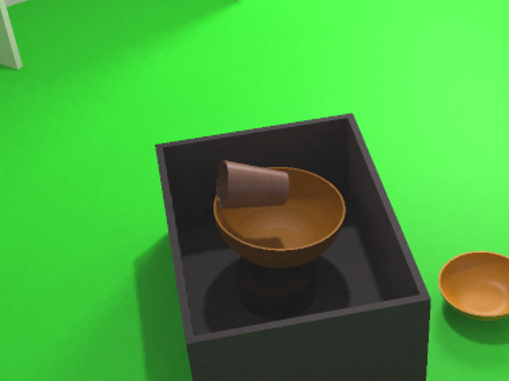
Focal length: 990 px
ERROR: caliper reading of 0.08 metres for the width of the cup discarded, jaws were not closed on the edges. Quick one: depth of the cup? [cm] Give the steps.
Physical size ≈ 5.6 cm
Opposite edges: (252, 166), (252, 206)
Apparent size = 206 - 166 = 40 px
Distance = focal length · physical size / apparent size = 990 · 5.6 / 40 = 138.6 cm
